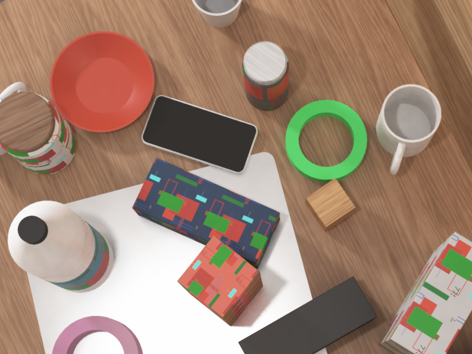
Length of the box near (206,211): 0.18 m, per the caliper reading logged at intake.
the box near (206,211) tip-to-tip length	0.18 m.
